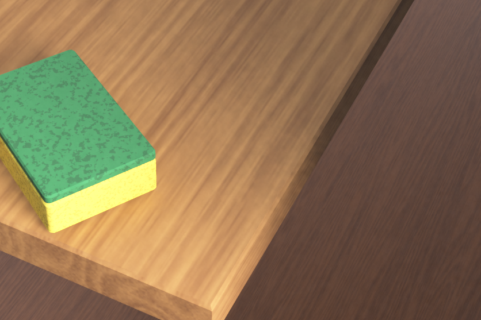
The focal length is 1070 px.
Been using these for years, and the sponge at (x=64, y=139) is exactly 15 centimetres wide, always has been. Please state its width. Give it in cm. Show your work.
True size ≈ 15.0 cm (from the question)
Answer: 15.0 cm
